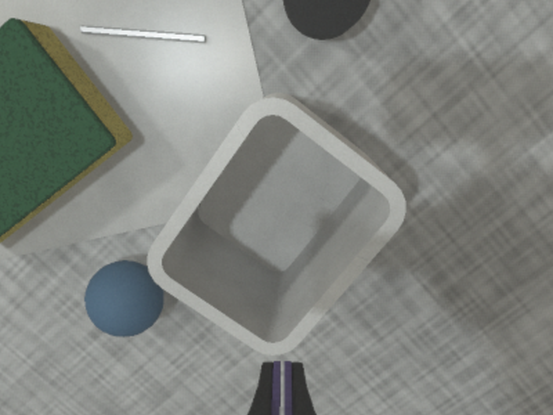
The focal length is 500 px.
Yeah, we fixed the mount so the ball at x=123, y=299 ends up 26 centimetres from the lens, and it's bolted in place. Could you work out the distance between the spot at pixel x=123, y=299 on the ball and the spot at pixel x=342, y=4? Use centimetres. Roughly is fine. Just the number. 18
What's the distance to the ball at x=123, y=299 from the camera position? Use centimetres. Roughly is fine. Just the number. 26
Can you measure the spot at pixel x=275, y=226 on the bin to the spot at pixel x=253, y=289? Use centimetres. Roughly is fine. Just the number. 5
